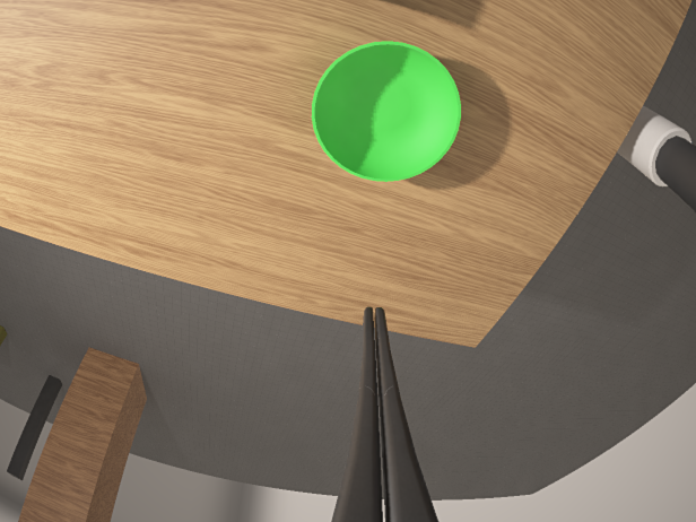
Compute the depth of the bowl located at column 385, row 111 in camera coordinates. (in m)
It's roughly 0.365 metres from the lens.

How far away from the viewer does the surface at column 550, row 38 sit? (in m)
About 0.305 metres.

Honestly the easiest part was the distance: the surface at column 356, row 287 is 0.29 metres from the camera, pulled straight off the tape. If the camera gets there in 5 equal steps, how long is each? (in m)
That would be 0.058 metres.

